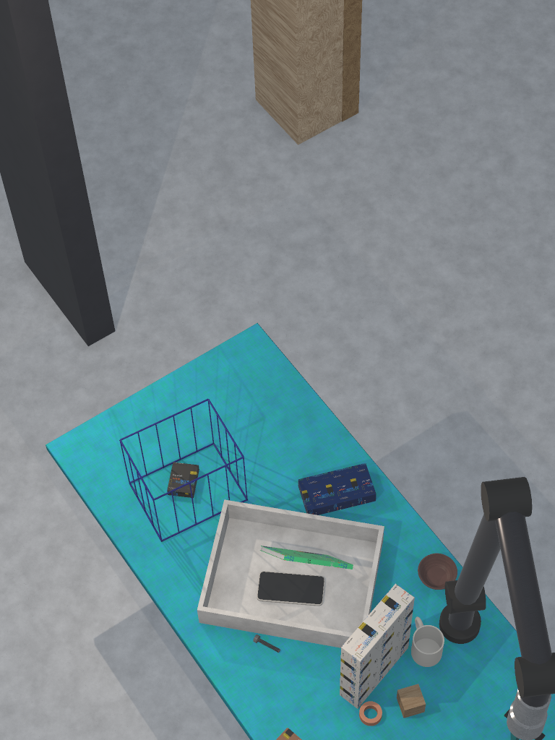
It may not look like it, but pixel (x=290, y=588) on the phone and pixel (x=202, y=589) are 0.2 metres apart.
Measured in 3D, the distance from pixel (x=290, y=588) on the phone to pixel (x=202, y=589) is 0.2 metres.
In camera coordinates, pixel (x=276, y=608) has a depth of 3.24 metres.
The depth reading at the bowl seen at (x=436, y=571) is 3.28 metres.
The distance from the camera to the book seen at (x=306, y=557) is 3.16 metres.
